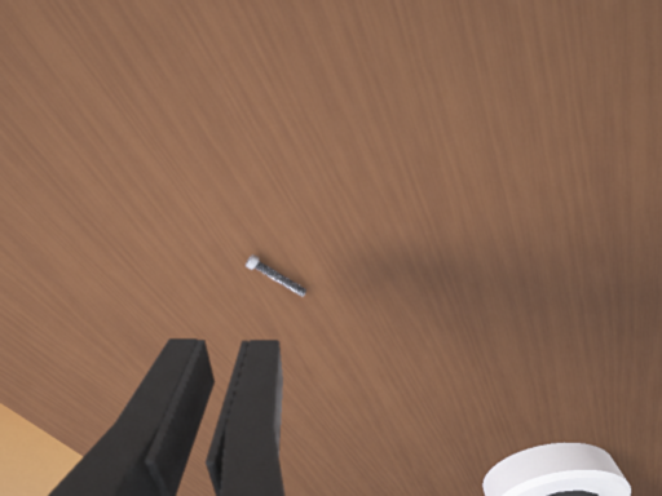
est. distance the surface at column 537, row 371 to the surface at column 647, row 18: 165mm
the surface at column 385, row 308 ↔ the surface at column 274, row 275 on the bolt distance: 56mm
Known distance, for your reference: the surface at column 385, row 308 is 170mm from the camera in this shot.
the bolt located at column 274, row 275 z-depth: 154mm
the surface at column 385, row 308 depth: 170mm
